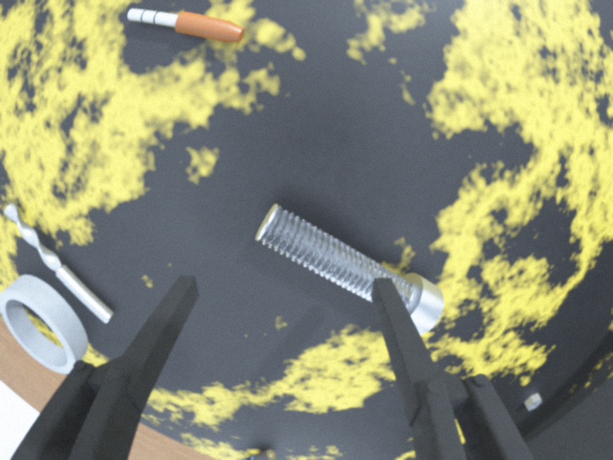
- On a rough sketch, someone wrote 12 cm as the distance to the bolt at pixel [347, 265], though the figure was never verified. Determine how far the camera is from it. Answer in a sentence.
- The distance from the camera to the bolt at pixel [347, 265] is 13.9 cm.
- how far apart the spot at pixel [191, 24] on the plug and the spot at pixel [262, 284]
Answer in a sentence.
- A straight line from the spot at pixel [191, 24] on the plug to the spot at pixel [262, 284] would be 14.2 cm long.
